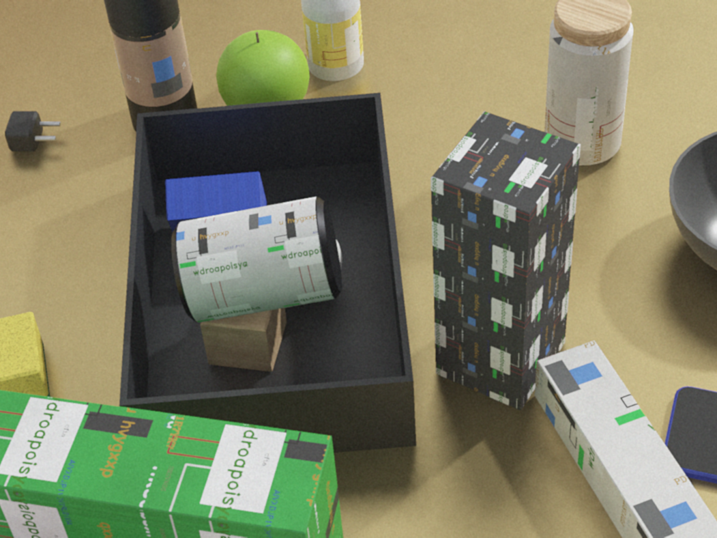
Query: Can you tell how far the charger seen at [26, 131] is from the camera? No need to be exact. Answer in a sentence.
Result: The charger seen at [26, 131] sits about 124 cm away.
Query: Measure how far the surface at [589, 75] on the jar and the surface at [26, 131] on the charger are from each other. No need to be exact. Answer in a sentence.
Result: It comes to 48 cm.
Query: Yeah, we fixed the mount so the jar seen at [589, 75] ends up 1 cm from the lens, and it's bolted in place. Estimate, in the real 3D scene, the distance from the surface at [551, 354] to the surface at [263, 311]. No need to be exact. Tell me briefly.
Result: About 21 cm apart.
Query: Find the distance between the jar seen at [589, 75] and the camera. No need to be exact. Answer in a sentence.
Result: About 112 cm, going by the photo. Is 1 cm a typo?
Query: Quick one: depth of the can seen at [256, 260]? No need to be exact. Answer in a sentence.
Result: The can seen at [256, 260] sits about 99 cm away.
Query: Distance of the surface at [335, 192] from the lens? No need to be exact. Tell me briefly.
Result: Somewhere near 119 cm.
